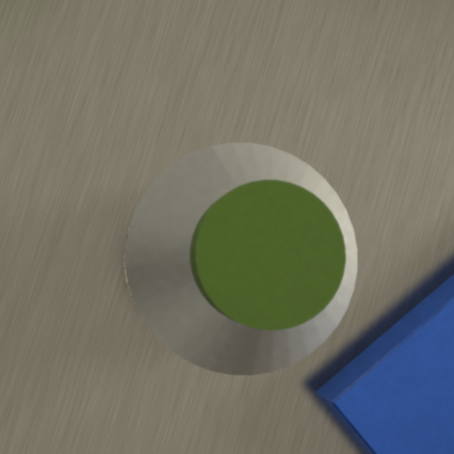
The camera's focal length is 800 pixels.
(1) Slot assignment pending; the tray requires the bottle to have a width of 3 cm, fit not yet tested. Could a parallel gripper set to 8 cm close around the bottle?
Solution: Yep
